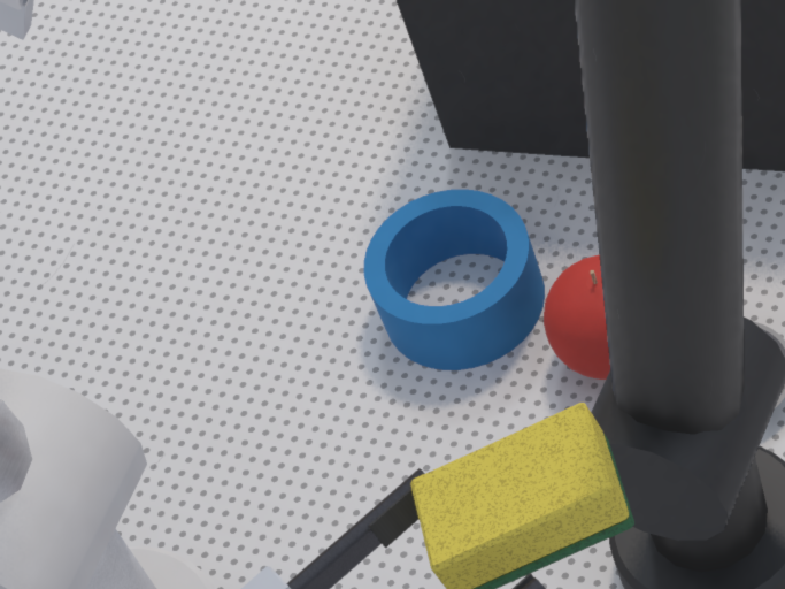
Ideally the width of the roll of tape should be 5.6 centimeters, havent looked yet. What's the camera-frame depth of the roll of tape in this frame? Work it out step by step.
Real span ≈ 10.0 cm
Edges: (378, 312), (531, 247)
Span in pixels = sqrt((531 - 378)^2 + (312 - 247)^2) = 166 px
Focal length ≈ 2380 px
Depth = focal length * real span / span in pixels = 2380 * 10.0 / 166 = 143.4 cm
